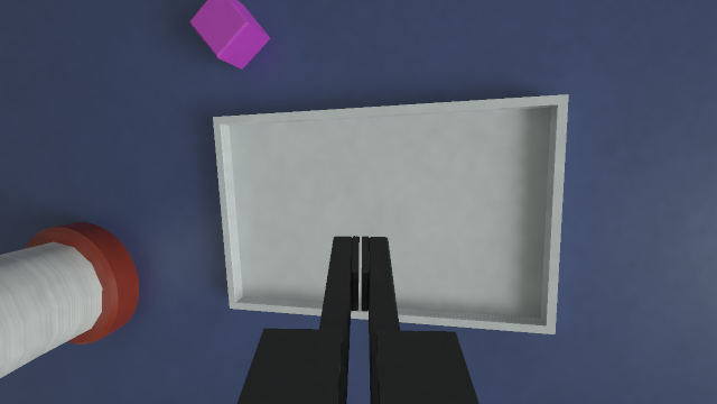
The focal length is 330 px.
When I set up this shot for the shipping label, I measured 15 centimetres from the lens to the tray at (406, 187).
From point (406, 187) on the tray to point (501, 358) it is 9 centimetres.
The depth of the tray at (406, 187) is 15 centimetres.
